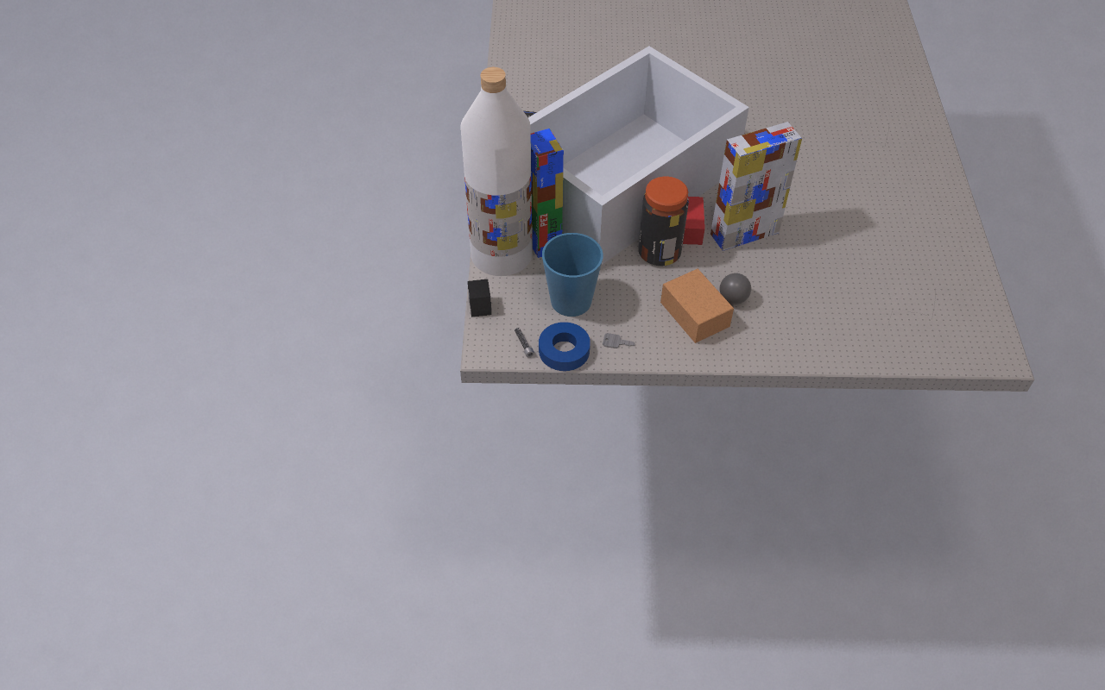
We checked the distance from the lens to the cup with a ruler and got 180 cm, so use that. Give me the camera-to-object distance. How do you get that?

Distance = 180.0 cm (from the question)
Answer: 180.0 cm
